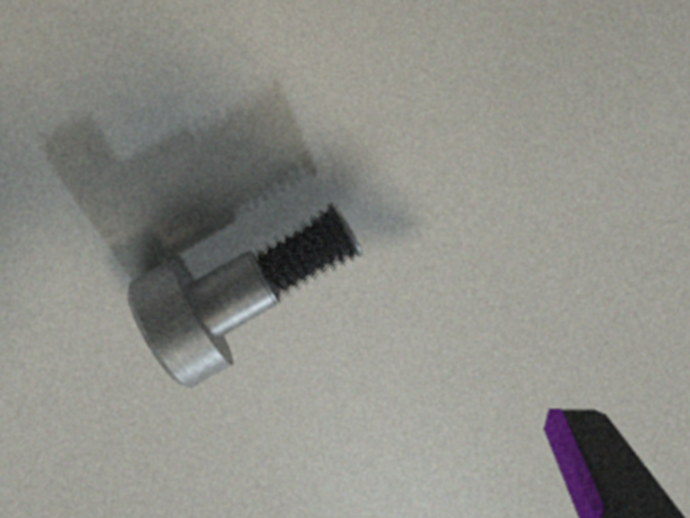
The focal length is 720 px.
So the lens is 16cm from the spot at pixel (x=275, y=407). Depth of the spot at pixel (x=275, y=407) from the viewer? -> 16cm
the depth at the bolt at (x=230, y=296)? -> 12.4cm
